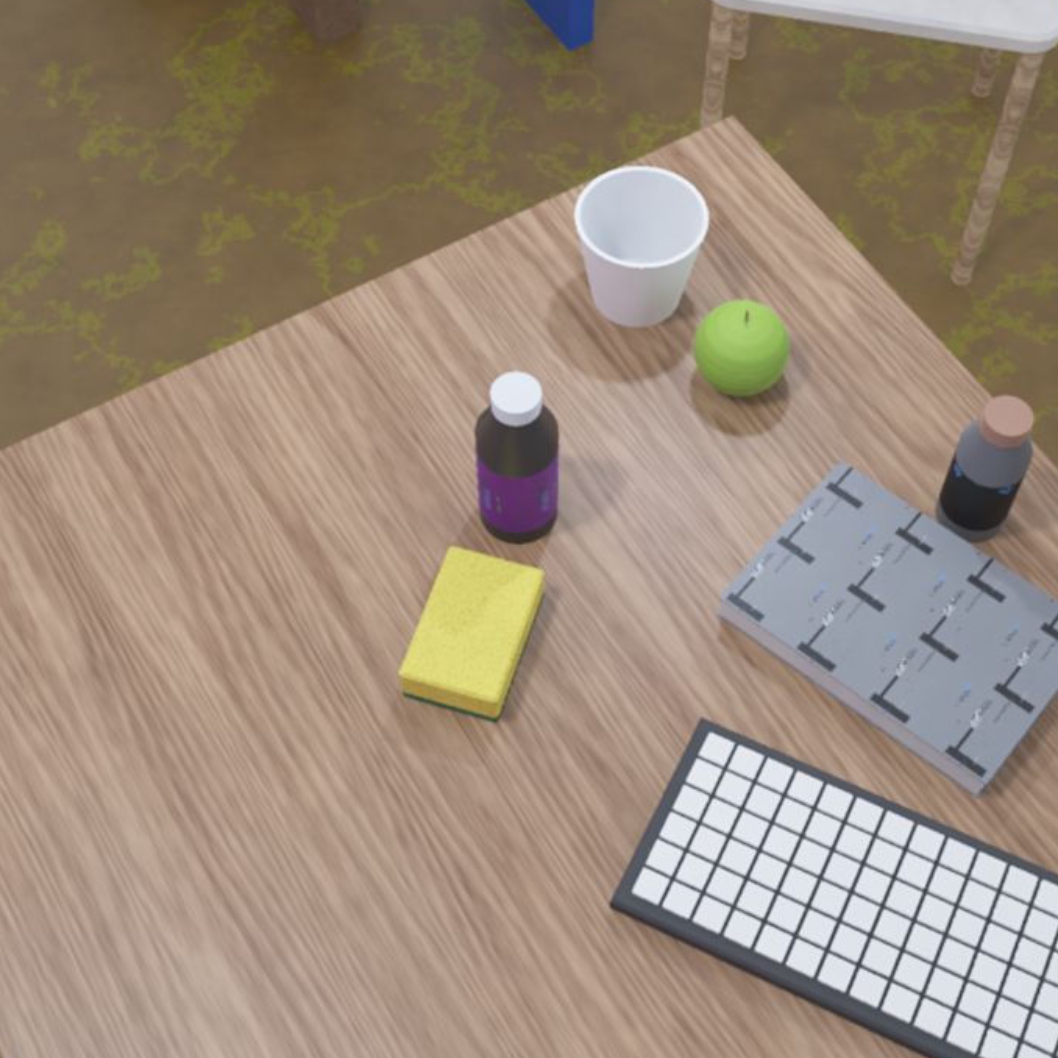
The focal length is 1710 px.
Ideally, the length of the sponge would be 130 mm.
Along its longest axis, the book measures 197 mm.
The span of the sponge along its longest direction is 99 mm.
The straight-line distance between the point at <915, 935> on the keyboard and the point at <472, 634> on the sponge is 314 mm.
